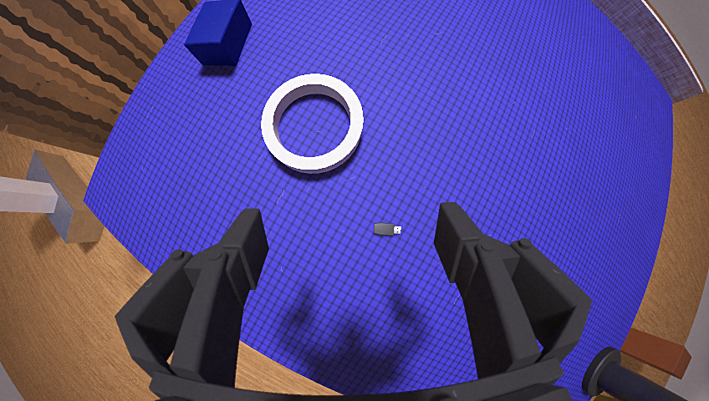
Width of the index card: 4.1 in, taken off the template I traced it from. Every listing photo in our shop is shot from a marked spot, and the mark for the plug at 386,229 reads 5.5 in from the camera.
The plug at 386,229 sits 5.5 in from the camera.
